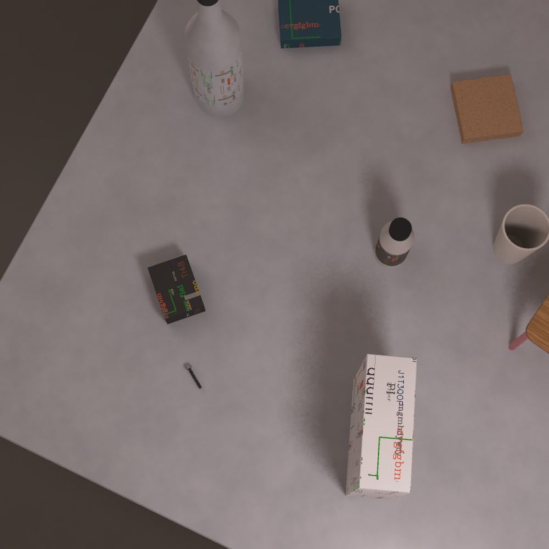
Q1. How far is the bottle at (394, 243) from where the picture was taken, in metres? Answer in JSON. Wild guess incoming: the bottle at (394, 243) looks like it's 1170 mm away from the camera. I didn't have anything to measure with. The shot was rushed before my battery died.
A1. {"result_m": 1.34}

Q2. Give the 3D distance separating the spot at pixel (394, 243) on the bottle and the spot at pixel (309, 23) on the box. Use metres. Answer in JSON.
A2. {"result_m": 0.4}

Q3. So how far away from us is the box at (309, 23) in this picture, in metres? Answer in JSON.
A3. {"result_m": 1.51}

